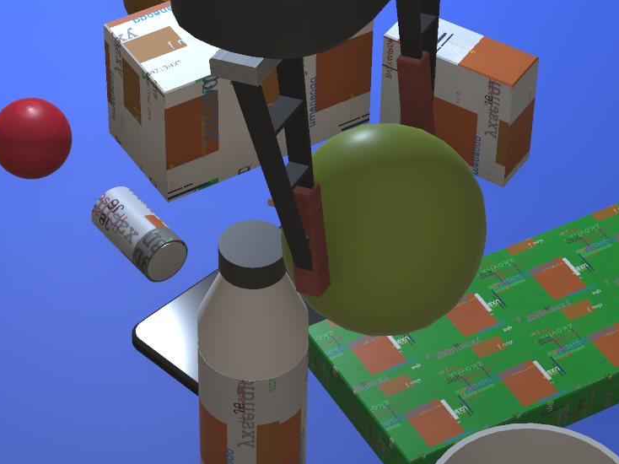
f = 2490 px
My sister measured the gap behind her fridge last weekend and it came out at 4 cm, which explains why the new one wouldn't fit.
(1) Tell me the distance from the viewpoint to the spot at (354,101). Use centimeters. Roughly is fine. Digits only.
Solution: 134
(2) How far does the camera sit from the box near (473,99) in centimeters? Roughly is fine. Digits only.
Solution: 129
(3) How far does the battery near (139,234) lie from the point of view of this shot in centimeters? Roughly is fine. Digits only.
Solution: 126
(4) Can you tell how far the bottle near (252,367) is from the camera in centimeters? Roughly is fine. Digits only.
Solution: 109
